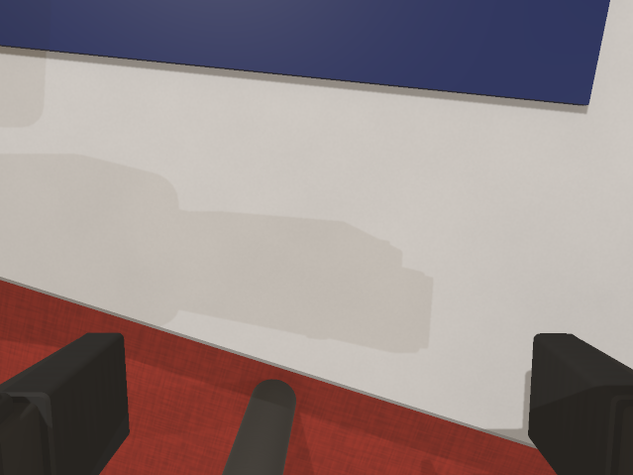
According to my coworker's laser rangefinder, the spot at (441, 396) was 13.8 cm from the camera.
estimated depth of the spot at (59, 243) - 13.6 cm
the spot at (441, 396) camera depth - 13.8 cm
